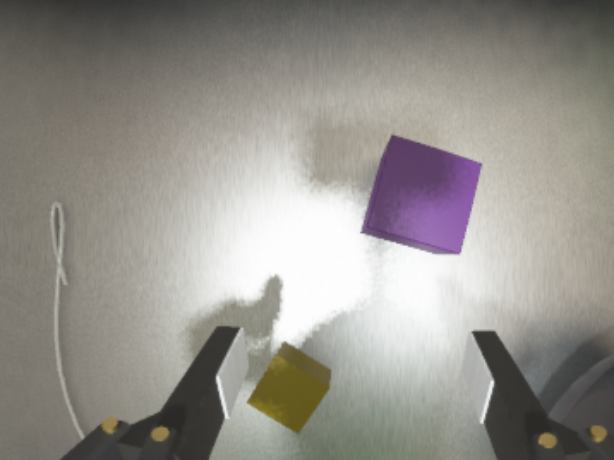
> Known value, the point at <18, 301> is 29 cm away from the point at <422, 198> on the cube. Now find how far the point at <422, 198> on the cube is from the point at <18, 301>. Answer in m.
That's given as 0.29 meters.
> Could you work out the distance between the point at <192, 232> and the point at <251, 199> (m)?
0.041 meters
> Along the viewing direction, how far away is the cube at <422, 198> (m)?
0.176 meters.
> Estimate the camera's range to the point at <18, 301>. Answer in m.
That's 0.24 meters.
